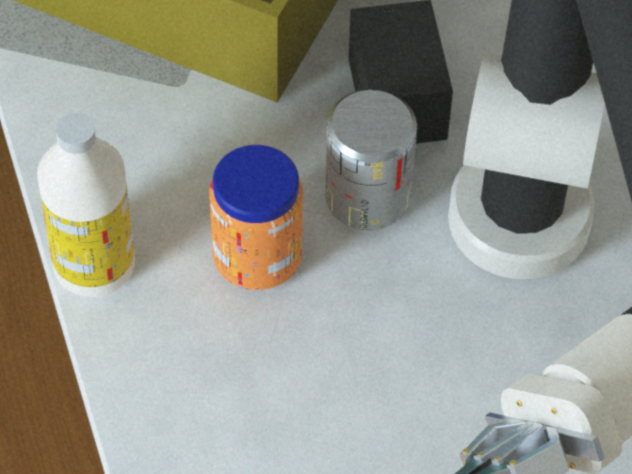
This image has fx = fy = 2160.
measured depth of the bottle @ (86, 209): 1.7 meters.
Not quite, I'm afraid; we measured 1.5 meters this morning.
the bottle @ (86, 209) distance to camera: 1.5 meters.
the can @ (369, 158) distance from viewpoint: 1.6 meters.
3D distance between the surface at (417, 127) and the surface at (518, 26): 0.2 meters.
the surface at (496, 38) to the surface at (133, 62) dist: 0.3 meters.
